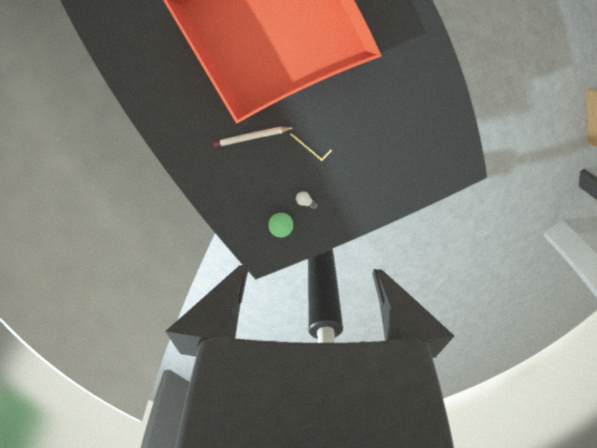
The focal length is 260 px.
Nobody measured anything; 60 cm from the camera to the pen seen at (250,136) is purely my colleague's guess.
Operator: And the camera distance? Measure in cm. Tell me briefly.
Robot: It's roughly 38.3 cm from the lens.
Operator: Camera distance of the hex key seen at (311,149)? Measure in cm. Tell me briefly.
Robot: 40.2 cm or so.
